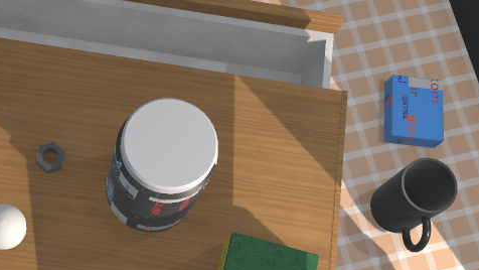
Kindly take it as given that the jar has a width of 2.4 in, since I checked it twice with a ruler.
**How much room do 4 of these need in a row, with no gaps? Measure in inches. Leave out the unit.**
9.6

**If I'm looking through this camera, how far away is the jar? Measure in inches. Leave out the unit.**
20.5

